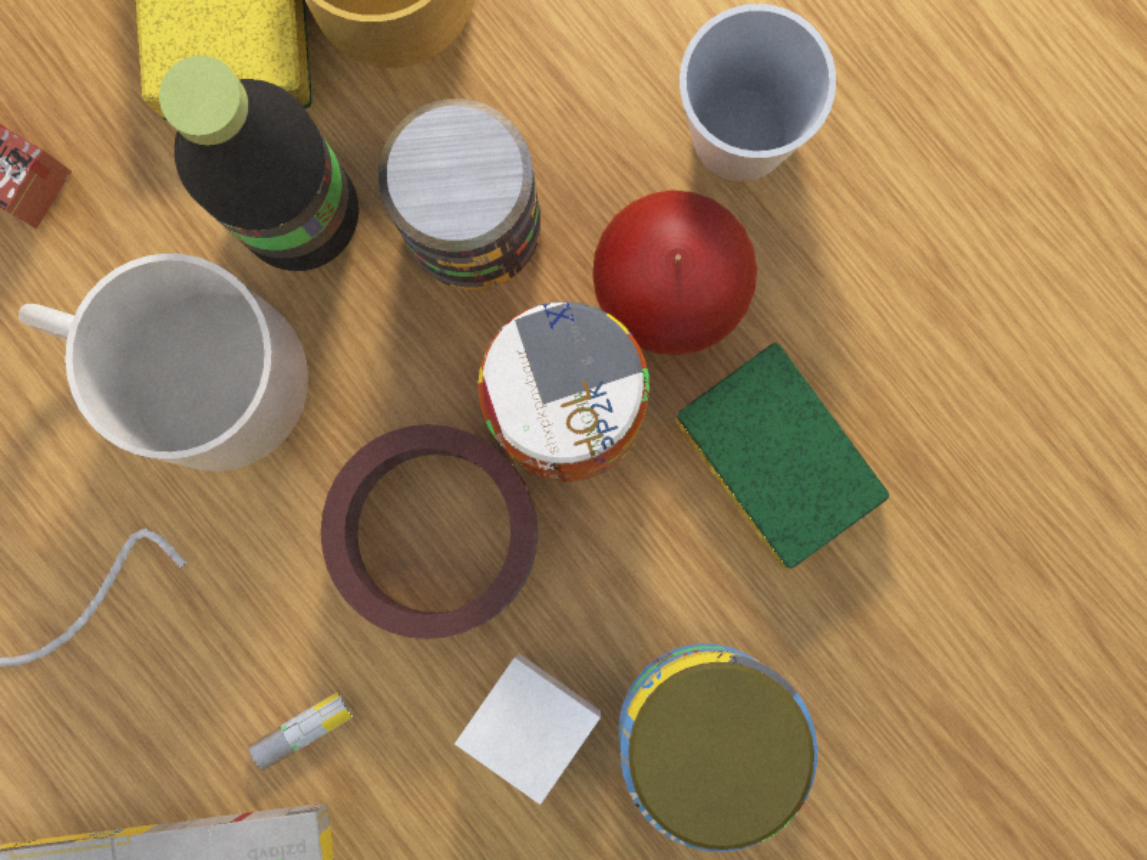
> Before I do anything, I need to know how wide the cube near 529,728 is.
47 mm
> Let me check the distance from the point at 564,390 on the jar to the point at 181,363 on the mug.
221 mm
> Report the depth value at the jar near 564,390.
822 mm
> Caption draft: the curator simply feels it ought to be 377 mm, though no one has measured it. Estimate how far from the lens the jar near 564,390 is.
822 mm
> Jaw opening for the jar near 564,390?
71 mm
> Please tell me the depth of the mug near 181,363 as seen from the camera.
942 mm
